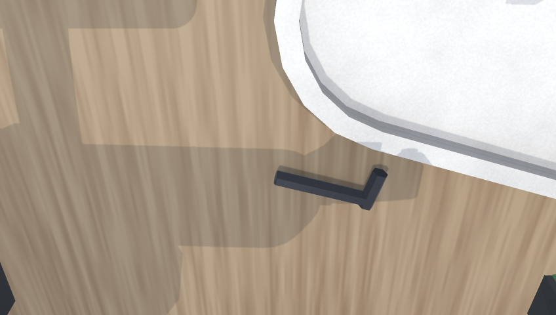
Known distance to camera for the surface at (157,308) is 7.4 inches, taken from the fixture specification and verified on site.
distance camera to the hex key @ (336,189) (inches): 6
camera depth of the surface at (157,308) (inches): 7.4
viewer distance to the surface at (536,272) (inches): 6.9
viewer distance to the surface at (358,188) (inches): 6.2
